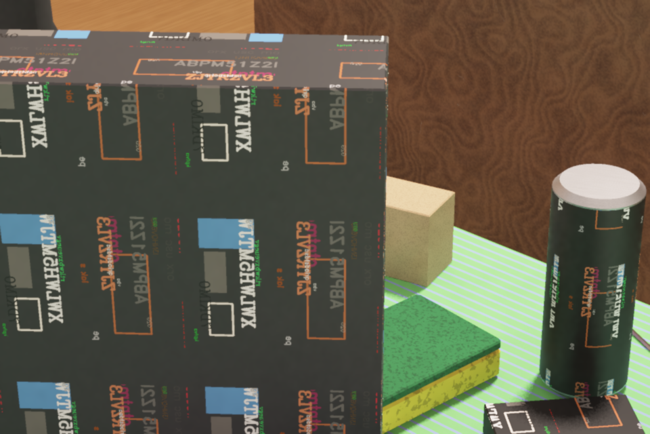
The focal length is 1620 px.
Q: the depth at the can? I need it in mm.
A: 920 millimeters
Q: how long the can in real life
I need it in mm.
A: 138 millimeters
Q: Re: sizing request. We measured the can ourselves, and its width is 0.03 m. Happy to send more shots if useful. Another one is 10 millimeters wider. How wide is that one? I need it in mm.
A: 40 millimeters
